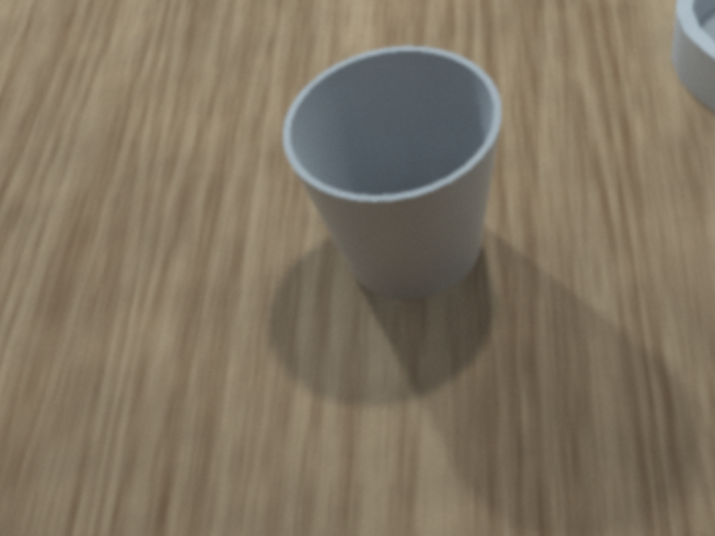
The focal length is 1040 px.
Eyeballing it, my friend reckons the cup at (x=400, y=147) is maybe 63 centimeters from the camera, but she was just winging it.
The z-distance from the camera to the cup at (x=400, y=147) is 49 centimeters.
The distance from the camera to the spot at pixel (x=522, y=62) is 56 centimeters.
